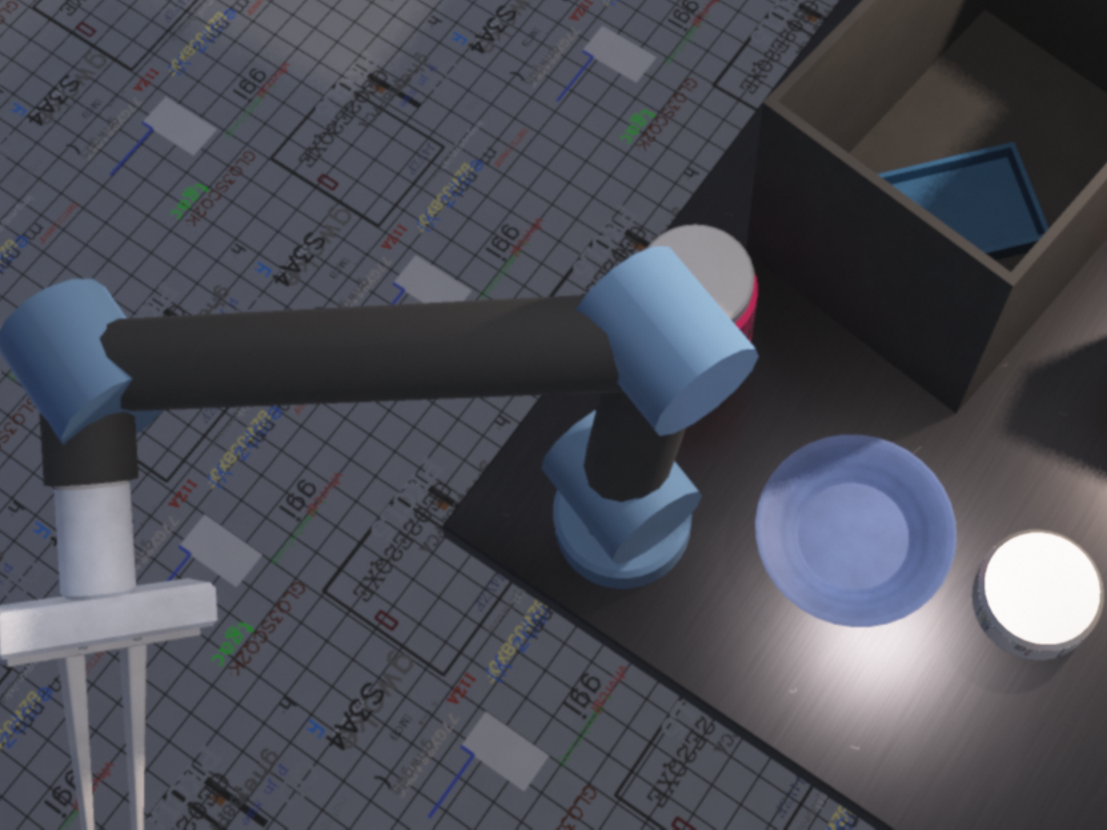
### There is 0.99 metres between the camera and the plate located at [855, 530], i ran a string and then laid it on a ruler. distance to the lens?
The plate located at [855, 530] has a depth from the camera of 0.99 metres.

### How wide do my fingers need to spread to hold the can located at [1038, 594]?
Width-wise, the can located at [1038, 594] comes in at 0.07 metres.

